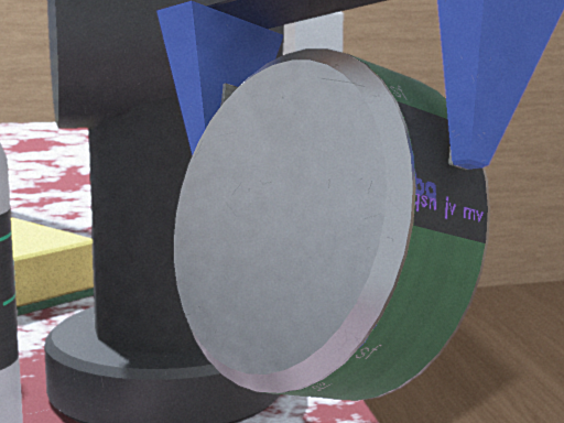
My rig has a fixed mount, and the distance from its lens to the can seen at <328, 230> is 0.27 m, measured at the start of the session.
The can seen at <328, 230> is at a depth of 0.27 m.
